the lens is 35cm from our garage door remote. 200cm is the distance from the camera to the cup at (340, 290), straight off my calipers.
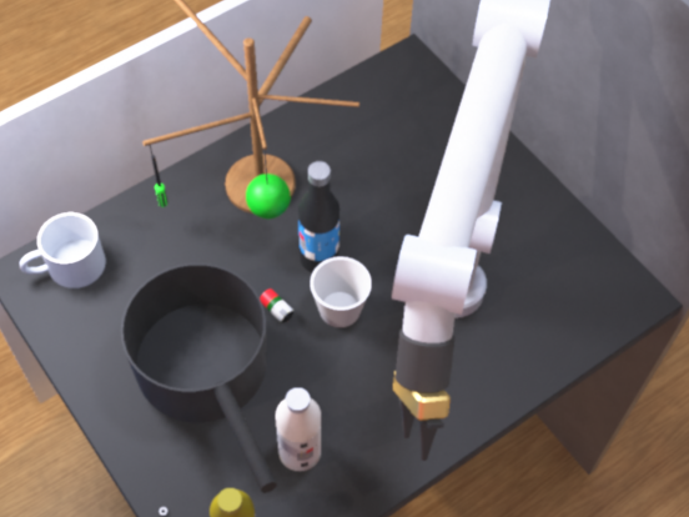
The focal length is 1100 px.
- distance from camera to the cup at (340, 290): 200cm
